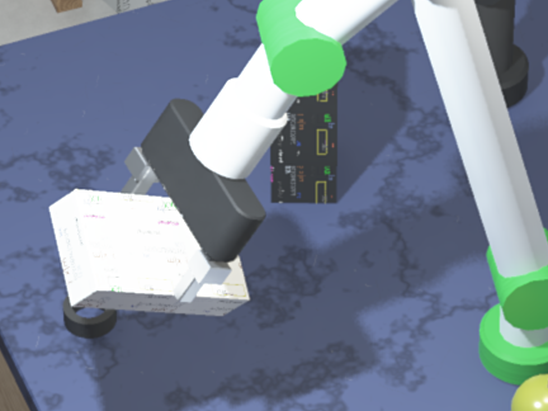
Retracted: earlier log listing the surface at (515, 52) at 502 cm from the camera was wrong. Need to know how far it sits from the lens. 361 cm
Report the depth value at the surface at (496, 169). 316 cm
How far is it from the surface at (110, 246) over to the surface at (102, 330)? 25 cm
